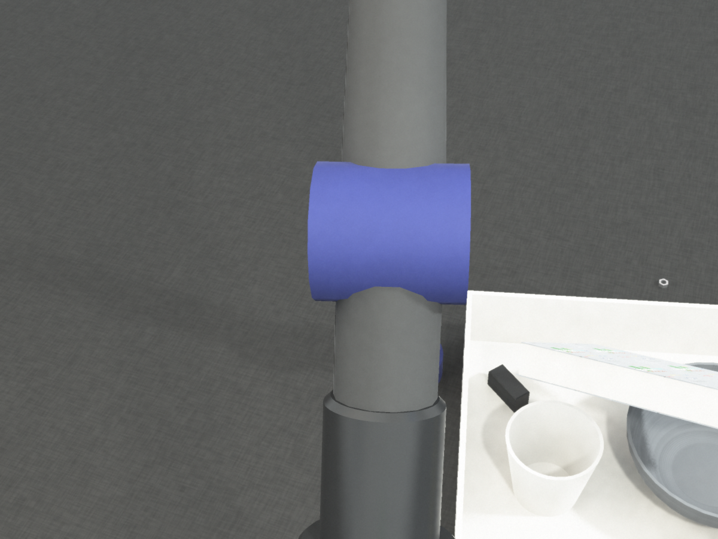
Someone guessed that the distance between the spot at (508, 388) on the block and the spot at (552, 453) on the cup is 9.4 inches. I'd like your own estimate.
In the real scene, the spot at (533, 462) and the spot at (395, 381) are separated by 22.8 inches, point to point.
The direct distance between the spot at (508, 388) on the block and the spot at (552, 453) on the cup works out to 3.3 inches.
